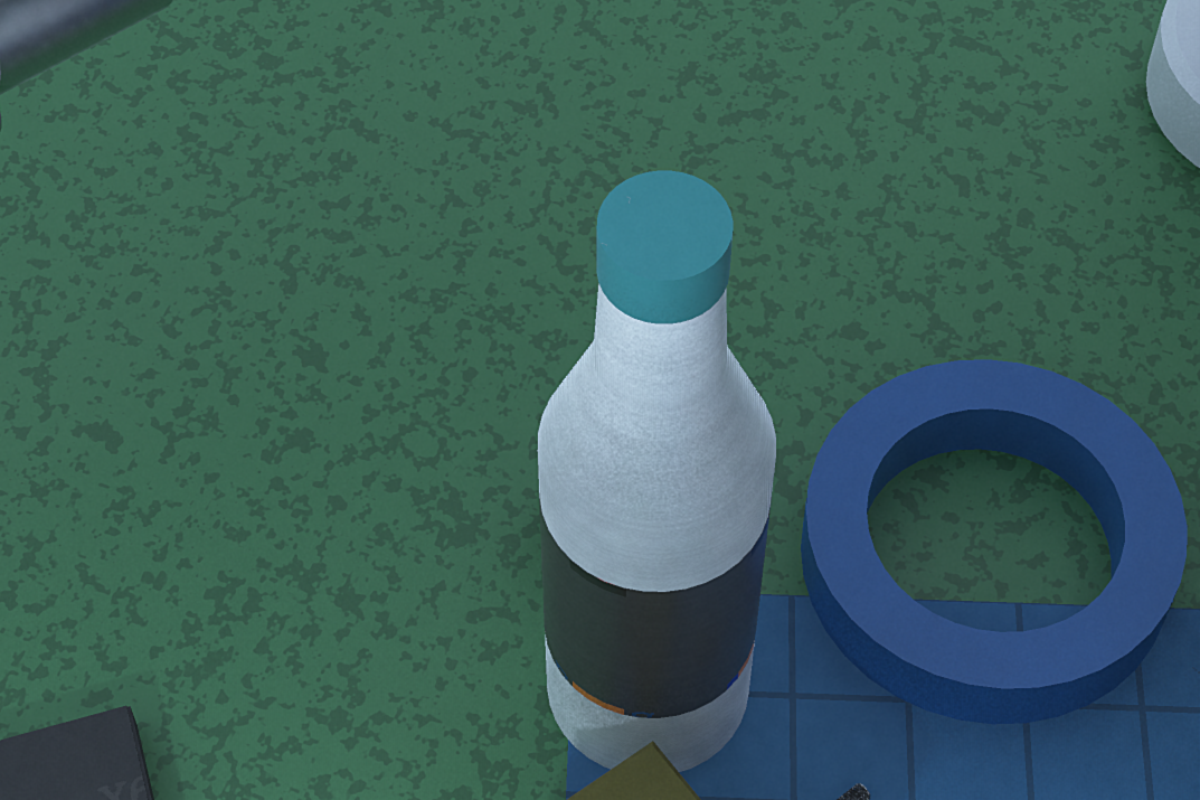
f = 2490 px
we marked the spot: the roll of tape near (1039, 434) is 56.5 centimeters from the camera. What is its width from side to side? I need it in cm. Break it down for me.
Depth: about 56.5 cm, as given
Opposite edges: (813, 467), (1167, 615)
Size in pixels = sqrt((1167 - 813)^2 + (615 - 467)^2) = 384 px
Actual size = depth * size in pixels / focal length = 56.5 * 384 / 2490 = 8.7 cm
